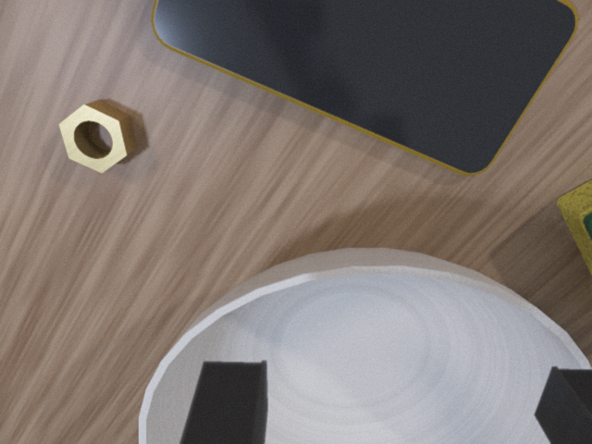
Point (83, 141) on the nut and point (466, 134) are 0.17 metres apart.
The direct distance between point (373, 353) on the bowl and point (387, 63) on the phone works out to 0.157 metres.
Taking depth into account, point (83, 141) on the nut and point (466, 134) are 0.17 metres apart.
